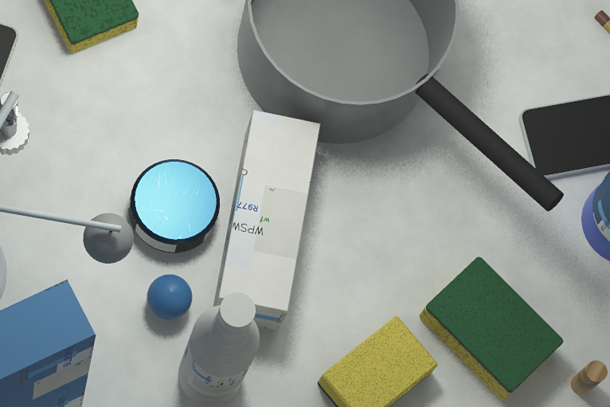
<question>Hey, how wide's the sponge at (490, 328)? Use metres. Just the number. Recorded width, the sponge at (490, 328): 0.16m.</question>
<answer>0.16</answer>
